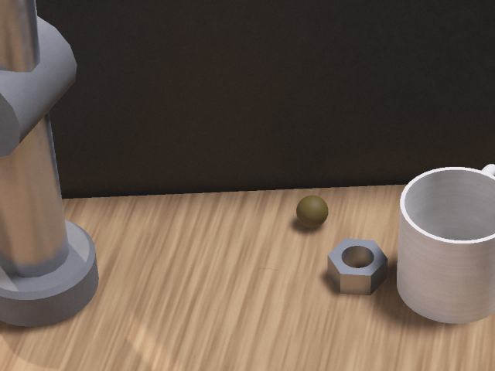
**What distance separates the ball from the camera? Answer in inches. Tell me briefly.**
44.9 in.

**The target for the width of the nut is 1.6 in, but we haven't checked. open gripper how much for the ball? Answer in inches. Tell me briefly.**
It measures about 0.9 in.

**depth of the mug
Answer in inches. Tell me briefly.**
It's about 40.8 in away.

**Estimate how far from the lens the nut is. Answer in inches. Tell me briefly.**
43.9 in.

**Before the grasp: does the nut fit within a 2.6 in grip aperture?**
Yes.

